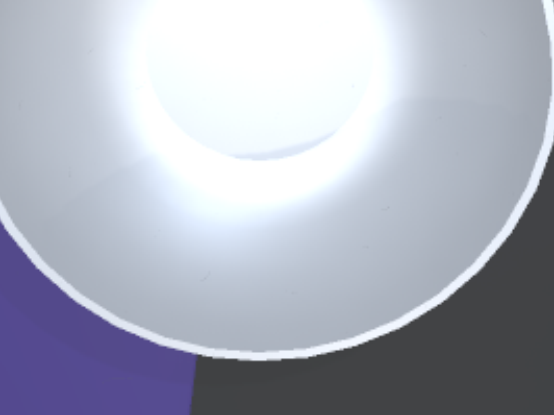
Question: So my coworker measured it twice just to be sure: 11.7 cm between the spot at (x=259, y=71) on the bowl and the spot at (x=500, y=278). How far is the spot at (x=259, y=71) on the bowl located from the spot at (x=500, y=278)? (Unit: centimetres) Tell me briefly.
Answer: You said it's 11.7 cm.

